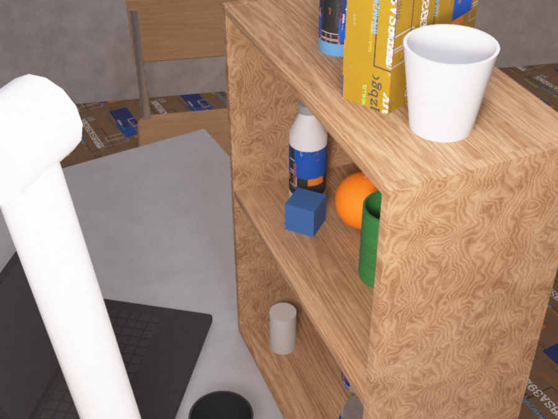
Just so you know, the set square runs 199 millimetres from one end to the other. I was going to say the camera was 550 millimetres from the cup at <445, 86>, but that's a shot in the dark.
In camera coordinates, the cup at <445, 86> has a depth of 730 millimetres.
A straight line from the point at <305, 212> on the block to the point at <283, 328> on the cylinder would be 276 millimetres long.
